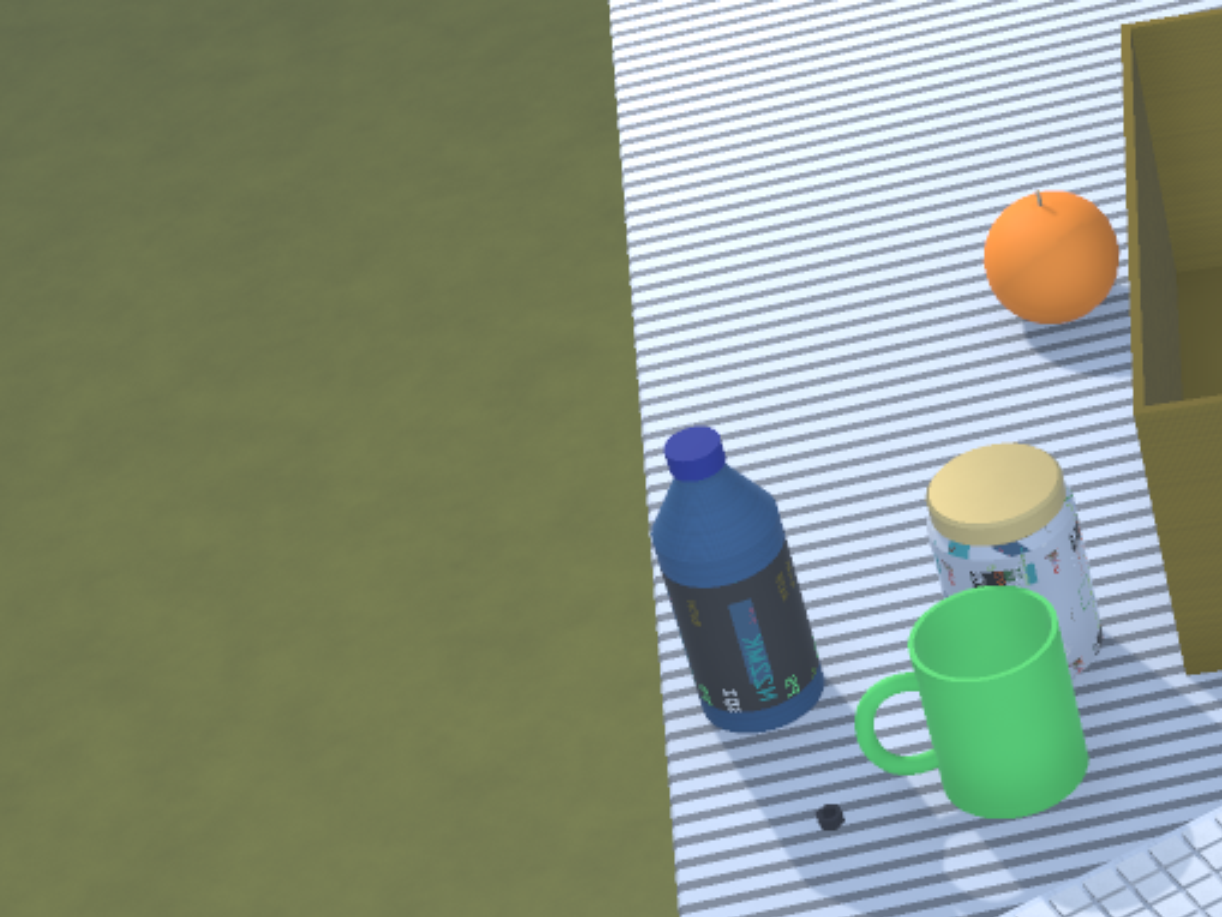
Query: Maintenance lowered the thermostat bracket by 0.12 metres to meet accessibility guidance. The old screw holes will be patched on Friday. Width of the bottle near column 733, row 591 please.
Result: Around 0.07 metres, I'd say.
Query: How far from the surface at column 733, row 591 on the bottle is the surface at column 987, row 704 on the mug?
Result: It's about 0.17 metres.
